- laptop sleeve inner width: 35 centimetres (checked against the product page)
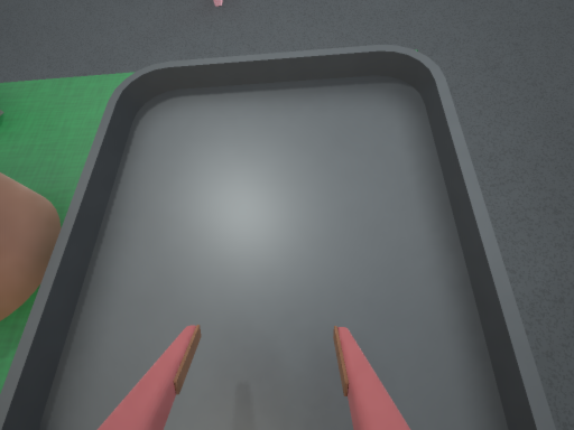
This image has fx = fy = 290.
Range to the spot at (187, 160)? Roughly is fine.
That's 24 centimetres.
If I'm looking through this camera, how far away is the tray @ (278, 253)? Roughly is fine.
Somewhere near 20 centimetres.
